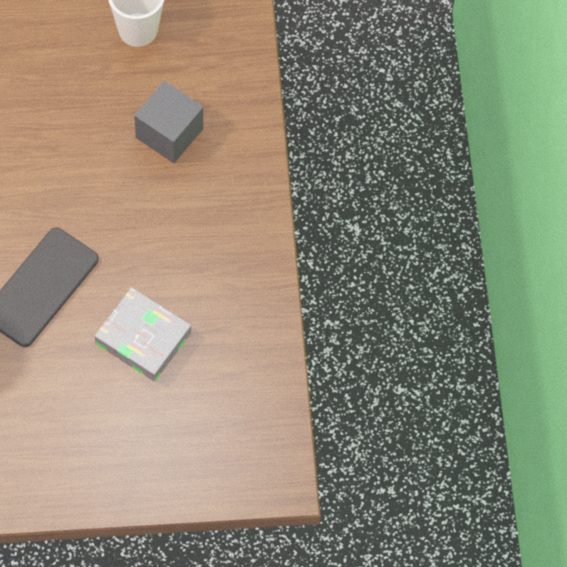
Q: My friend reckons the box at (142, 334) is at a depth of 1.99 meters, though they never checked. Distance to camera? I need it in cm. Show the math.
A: Physical span ≈ 8.7 cm
Edges: (111, 313), (174, 354)
Span in the image = √((174 − 111)² + (354 − 313)²) = 75 px
Focal length ≈ 2350 px
Depth = focal length × physical span / span in the image = 2350 × 8.7 / 75 = 272.6 cm
